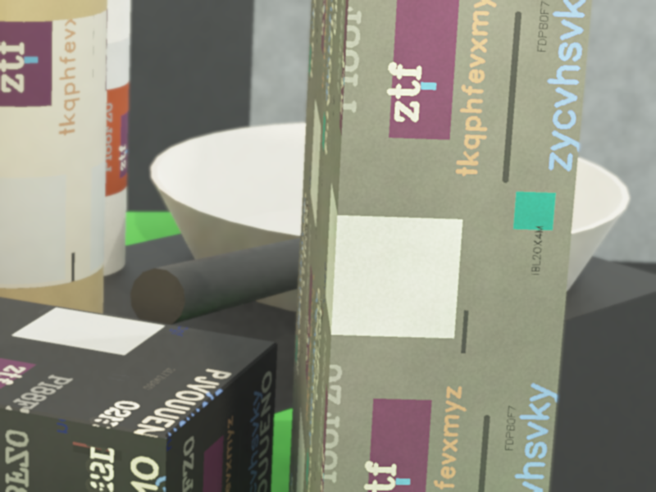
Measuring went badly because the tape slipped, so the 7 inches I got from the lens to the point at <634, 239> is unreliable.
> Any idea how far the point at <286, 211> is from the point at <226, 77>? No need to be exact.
They're about 68 inches apart.
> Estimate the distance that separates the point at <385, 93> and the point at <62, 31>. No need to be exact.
About 13 inches apart.
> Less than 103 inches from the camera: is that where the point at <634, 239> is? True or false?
false
